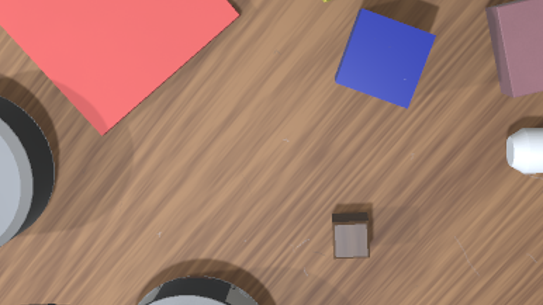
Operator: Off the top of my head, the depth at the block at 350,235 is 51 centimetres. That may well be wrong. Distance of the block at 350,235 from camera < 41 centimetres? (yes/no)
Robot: yes
